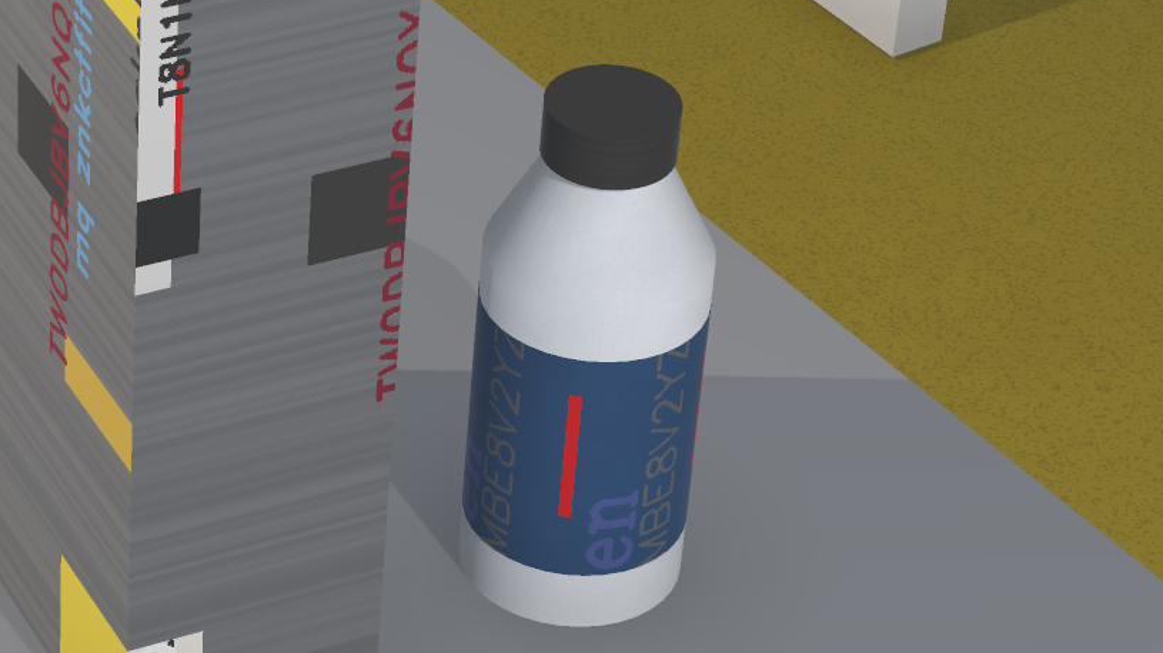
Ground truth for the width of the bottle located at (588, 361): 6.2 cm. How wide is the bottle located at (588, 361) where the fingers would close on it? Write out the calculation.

True size = 6.2 cm, as given
So the width is 6.2 cm.
